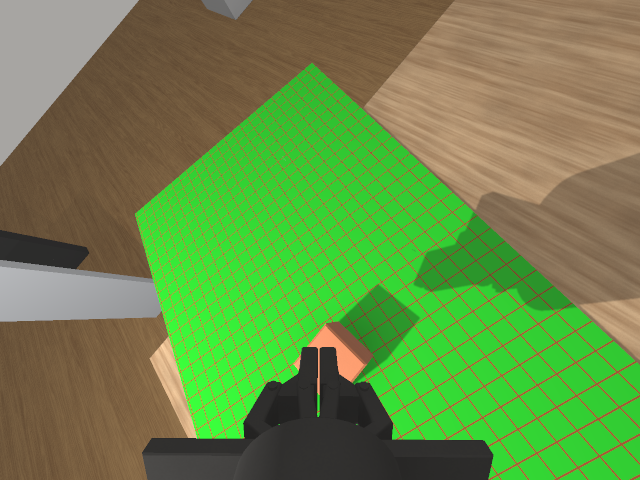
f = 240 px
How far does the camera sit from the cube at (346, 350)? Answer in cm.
About 17.5 centimeters from the camera.
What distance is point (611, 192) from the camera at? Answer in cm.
Roughly 18.3 centimeters from the viewpoint.
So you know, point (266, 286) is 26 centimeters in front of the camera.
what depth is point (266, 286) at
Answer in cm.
According to the information above, 26 centimeters.
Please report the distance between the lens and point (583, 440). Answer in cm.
Depth: 15.5 centimeters.
